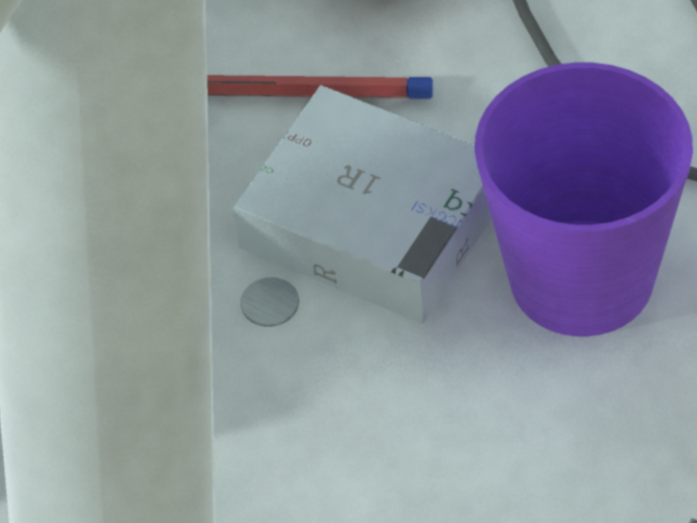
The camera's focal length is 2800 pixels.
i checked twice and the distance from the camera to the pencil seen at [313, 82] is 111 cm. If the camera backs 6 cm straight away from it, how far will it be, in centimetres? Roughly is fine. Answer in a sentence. It works out to 117 cm.
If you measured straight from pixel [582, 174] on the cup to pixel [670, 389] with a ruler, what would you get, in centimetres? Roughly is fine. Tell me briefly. Straight line: 9 cm.
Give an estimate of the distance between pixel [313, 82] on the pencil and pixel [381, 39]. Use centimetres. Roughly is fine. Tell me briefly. 4 cm
